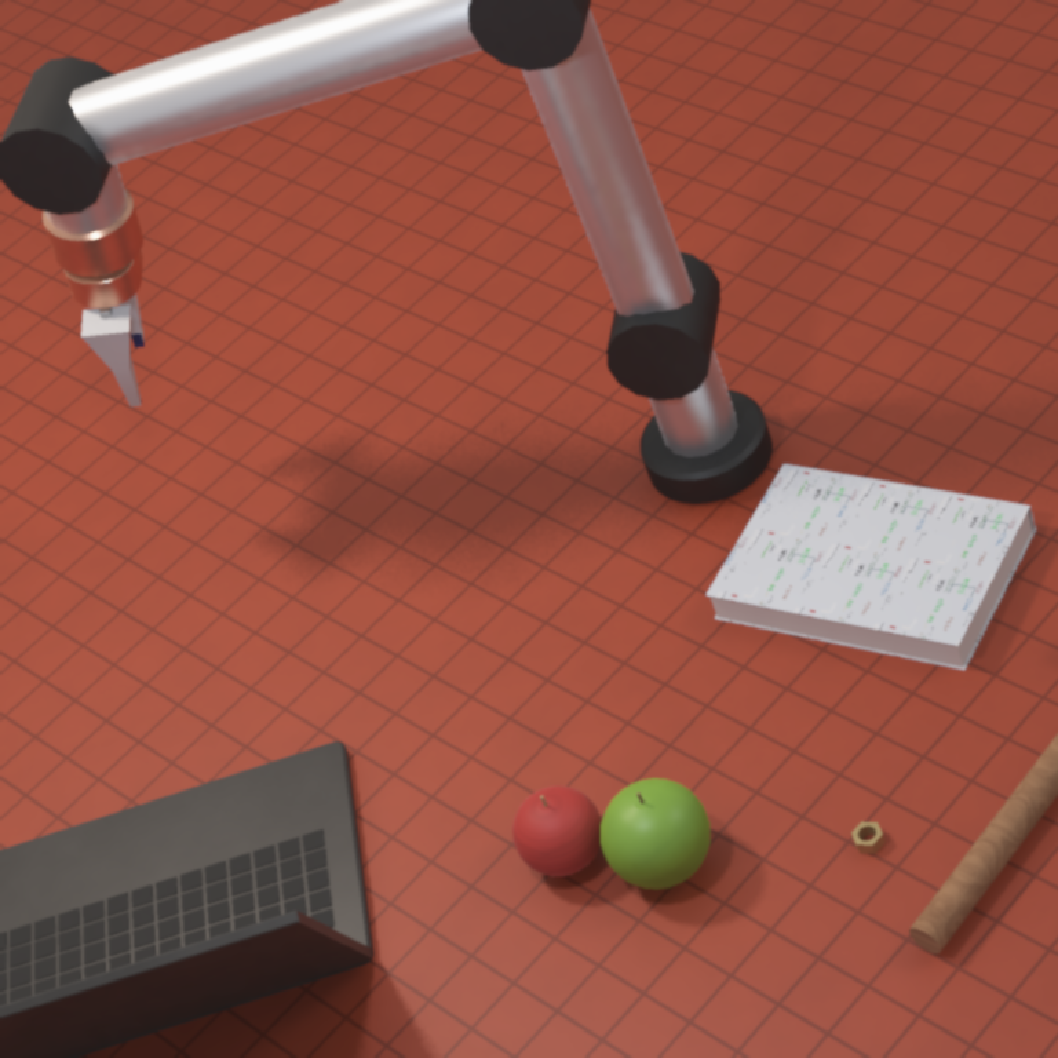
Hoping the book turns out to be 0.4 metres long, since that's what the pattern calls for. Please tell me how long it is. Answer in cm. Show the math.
Distance from the camera ≈ 193.3 cm
Opposite edges: (742, 537), (1004, 589)
Size in pixels = √((1004 - 742)² + (589 - 537)²) = 267 px
Focal length ≈ 2580 px
Actual size = distance from the camera · size in pixels / focal length = 193.3 · 267 / 2580 = 20.0 cm
